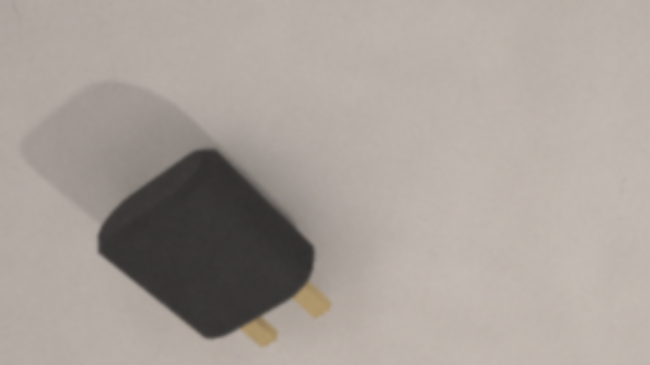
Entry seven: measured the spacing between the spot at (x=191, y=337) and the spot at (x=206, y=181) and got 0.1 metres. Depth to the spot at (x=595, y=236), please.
0.28 metres
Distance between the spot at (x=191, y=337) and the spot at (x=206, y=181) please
0.1 metres
